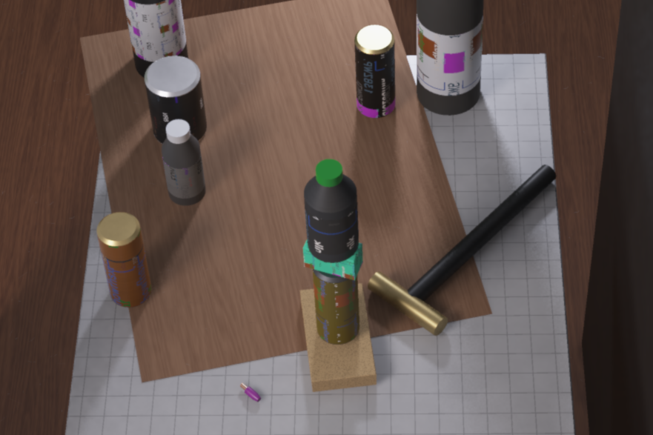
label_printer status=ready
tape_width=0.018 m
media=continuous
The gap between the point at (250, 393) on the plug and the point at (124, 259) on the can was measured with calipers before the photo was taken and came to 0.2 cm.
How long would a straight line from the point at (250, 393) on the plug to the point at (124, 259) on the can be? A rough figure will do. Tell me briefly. That 0.2 cm doesn't fit this picture. I'd estimate 0.2 m.
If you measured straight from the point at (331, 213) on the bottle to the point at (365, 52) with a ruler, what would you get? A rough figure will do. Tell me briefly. 0.4 m
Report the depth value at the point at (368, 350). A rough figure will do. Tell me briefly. Roughly 2.3 m from the viewpoint.
